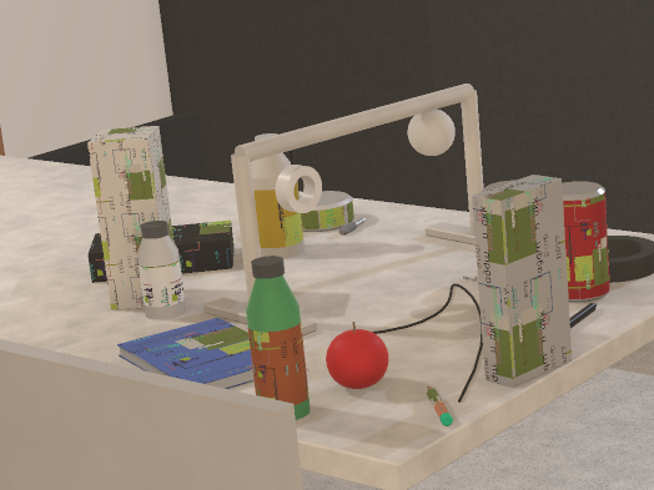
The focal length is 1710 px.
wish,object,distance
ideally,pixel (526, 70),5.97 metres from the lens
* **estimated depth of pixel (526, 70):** 4.62 metres.
